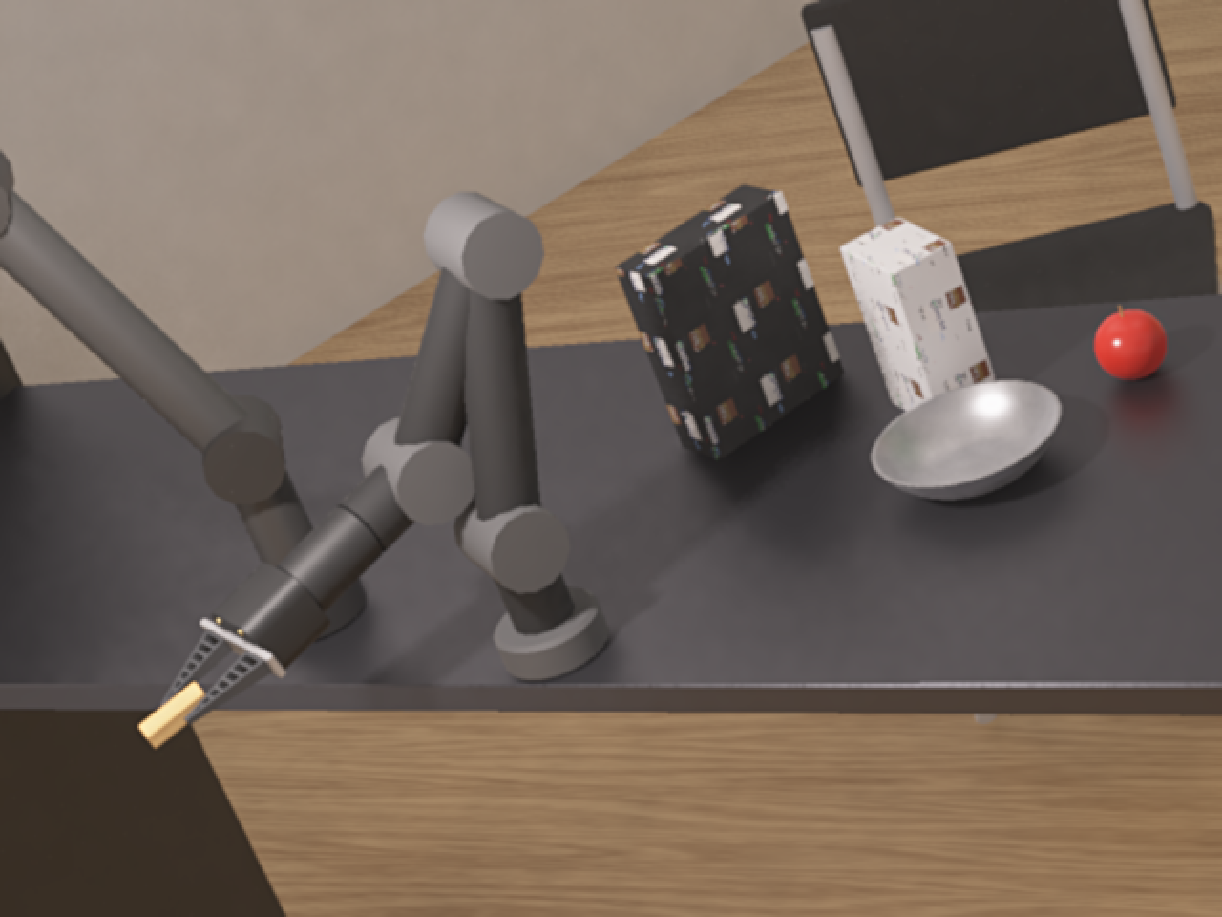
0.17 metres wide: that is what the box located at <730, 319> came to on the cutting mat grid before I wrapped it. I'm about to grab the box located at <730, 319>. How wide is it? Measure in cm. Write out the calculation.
Physical span = 17.0 cm (from the question)
Answer: 17.0 cm
